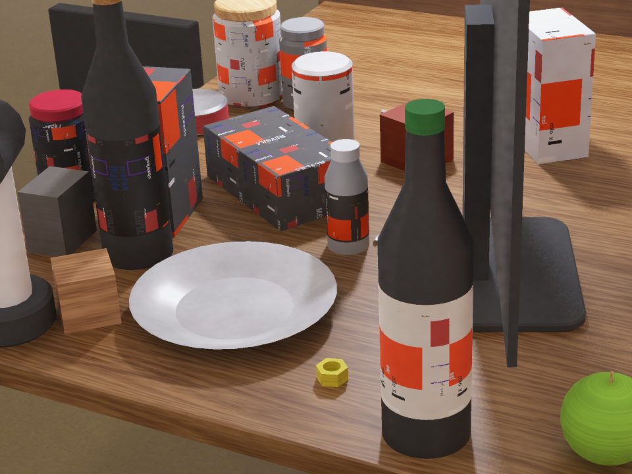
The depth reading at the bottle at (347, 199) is 137.9 cm.
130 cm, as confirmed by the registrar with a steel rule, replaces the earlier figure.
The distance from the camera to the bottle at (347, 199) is 130 cm.
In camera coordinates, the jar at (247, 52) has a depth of 162.7 cm.
